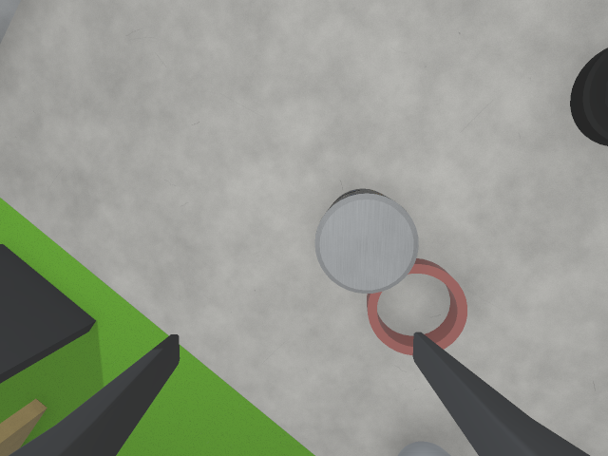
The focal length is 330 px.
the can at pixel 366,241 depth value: 23.4 cm.
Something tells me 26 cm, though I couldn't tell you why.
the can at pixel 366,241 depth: 23.4 cm.
